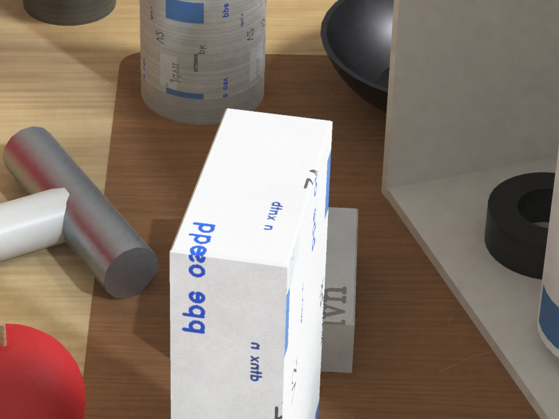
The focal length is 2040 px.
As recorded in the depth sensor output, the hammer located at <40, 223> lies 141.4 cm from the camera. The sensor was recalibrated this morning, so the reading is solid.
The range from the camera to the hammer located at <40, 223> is 141.4 cm.
